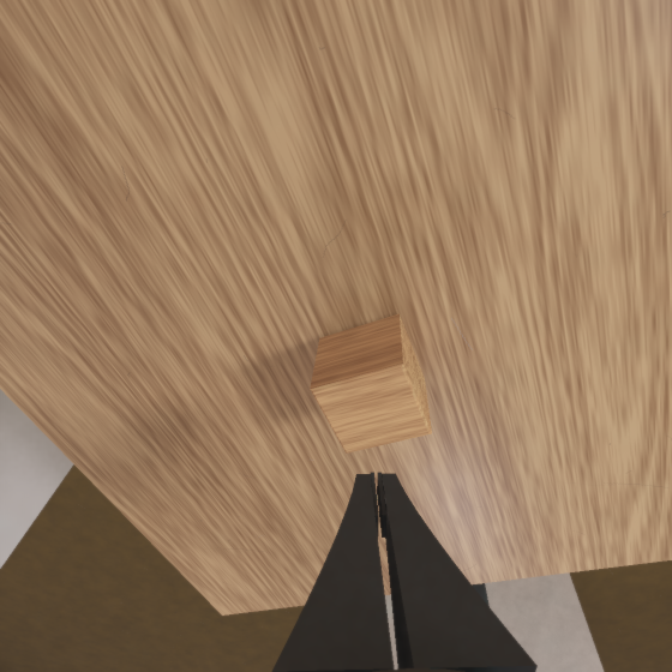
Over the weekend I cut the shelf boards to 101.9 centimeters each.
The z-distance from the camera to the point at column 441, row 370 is 20.9 centimeters.
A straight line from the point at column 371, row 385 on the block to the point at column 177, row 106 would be 11.8 centimeters long.
